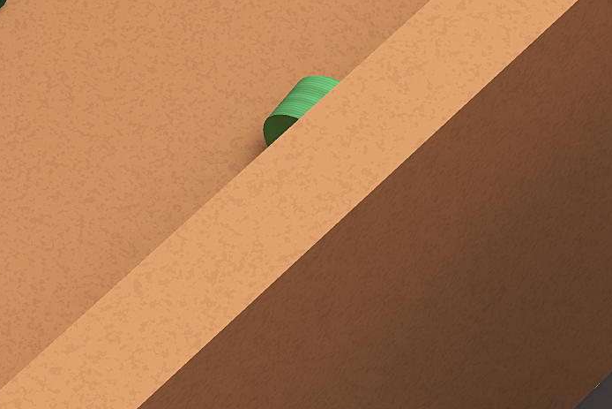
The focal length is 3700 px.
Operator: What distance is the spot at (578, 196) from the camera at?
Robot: 19.9 inches
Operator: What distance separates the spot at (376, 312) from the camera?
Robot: 18.5 inches
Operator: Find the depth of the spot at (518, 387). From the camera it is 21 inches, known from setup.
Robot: 21 inches
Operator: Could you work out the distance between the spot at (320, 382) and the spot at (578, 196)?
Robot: 2.1 inches
